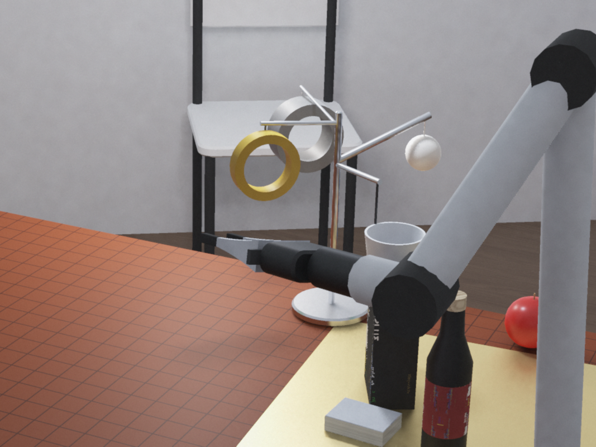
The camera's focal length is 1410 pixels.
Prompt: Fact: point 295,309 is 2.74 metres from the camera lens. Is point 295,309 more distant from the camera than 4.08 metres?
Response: no

